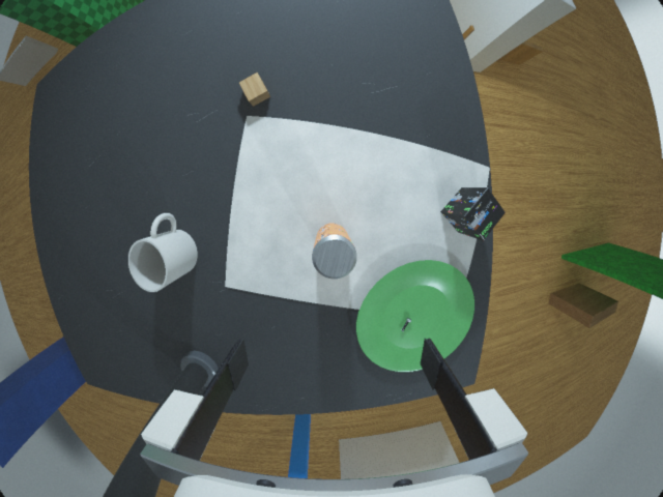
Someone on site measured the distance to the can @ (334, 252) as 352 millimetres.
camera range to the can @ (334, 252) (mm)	352
